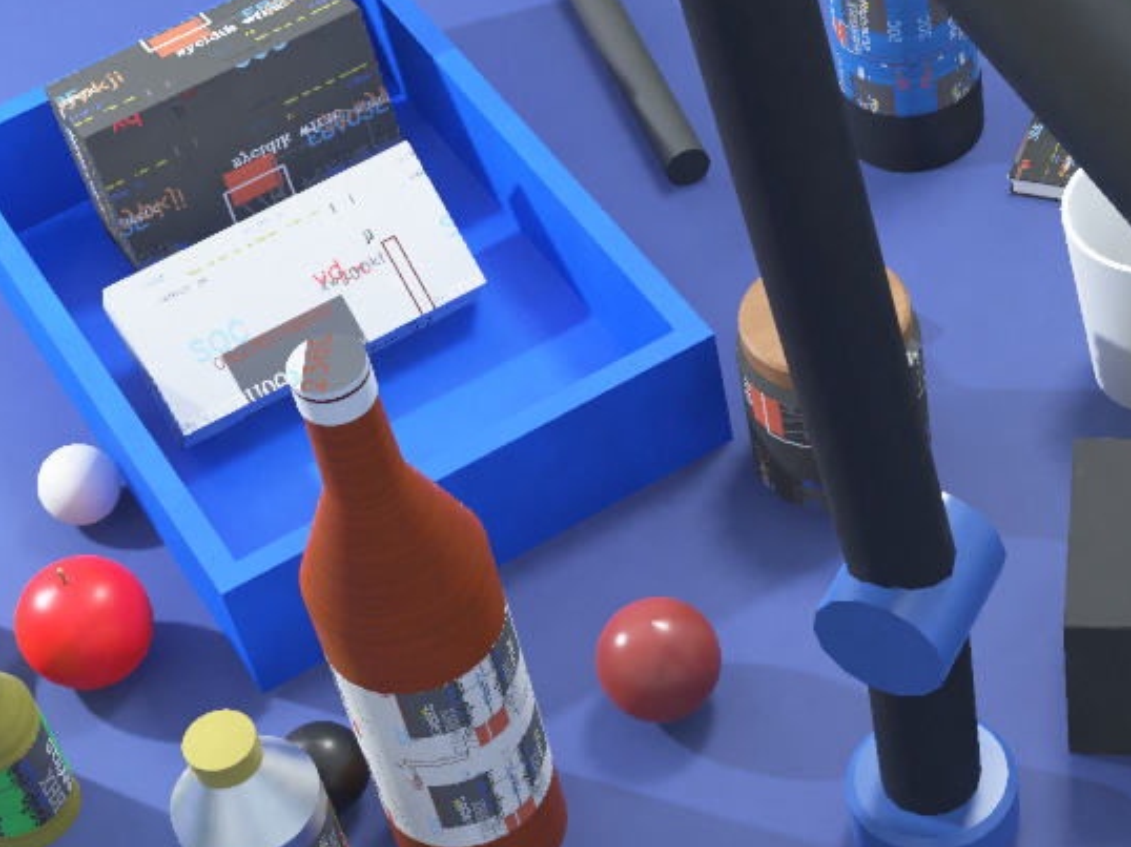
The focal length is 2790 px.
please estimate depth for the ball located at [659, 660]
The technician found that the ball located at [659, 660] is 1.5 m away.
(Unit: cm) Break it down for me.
Depth = 150.0 cm (your figure)
Answer: 150.0 cm
